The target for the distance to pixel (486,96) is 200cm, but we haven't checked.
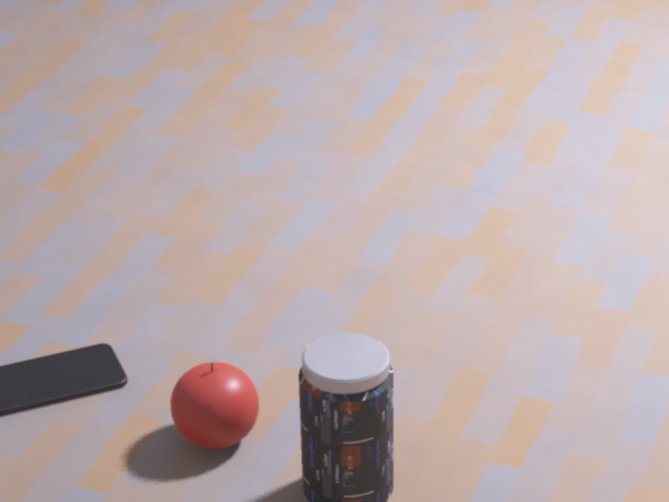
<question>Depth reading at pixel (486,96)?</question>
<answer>The camera sees pixel (486,96) at a depth of 227cm.</answer>
